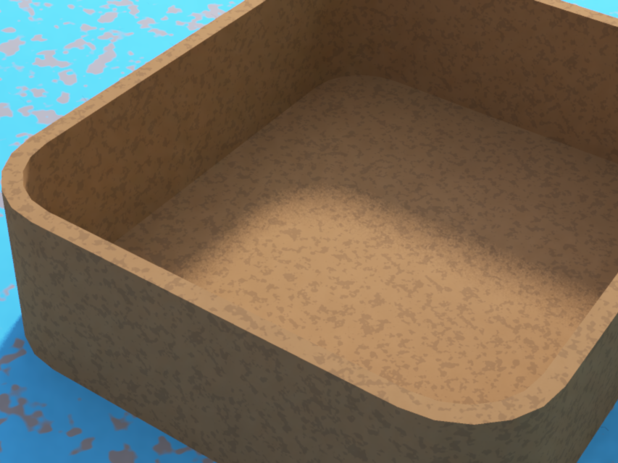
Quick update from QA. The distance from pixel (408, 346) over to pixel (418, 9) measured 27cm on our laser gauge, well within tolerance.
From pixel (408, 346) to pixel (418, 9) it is 27cm.
